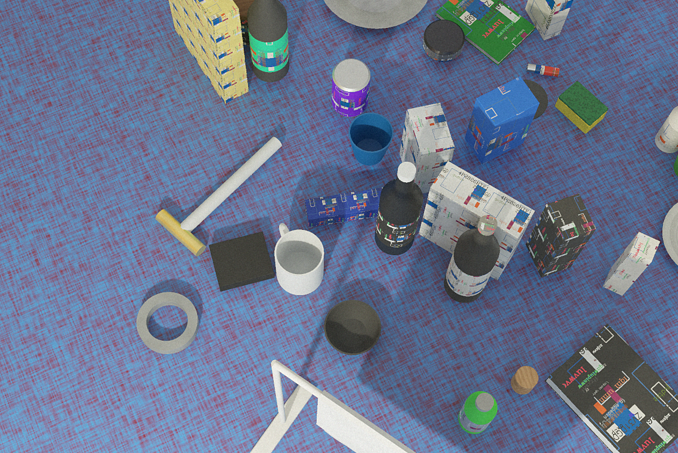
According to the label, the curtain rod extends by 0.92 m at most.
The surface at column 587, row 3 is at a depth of 2.22 m.
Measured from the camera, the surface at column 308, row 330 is 1.93 m away.
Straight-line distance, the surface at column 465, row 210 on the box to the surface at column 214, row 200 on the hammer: 0.5 m.
